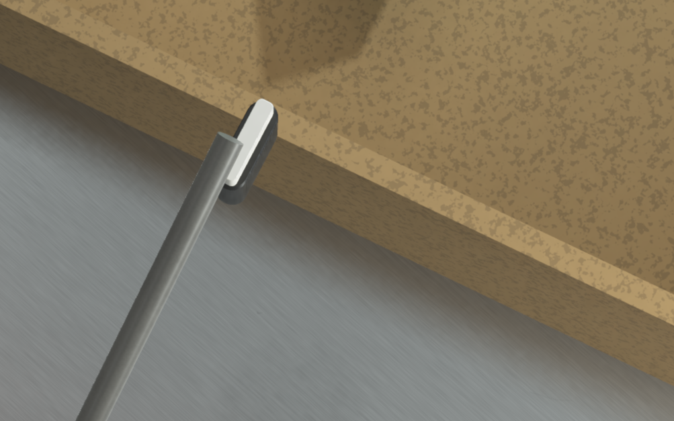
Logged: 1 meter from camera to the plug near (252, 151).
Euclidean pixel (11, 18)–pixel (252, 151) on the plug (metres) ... 0.26
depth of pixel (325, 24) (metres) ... 1.33
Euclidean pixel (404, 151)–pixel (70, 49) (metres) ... 0.16
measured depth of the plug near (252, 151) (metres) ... 1
